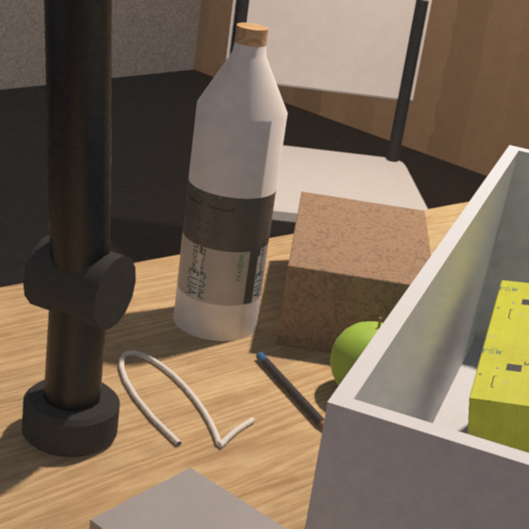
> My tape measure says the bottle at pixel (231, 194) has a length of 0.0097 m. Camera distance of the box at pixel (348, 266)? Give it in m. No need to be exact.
1.07 m
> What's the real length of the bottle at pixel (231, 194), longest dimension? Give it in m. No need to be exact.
0.0097 m can't be right. It looks like about 0.32 m.
